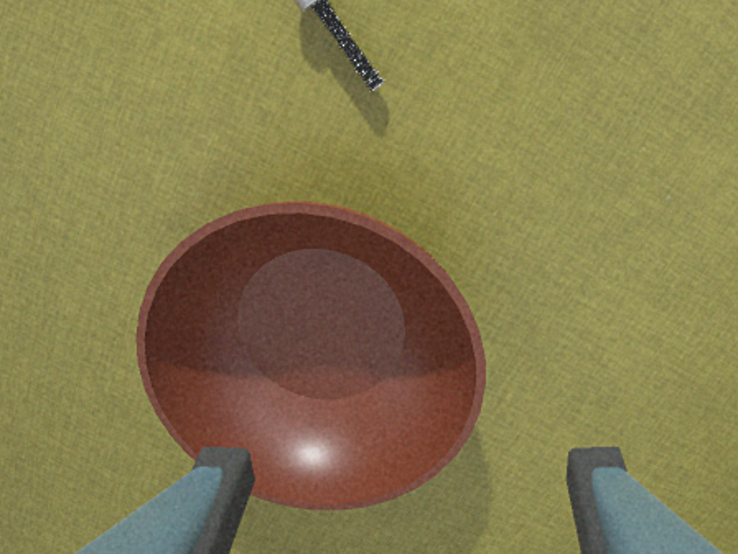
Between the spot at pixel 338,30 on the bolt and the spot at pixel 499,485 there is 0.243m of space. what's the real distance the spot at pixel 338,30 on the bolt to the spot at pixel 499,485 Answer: 0.243m
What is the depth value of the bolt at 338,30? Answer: 0.273m
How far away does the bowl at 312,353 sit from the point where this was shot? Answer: 0.339m
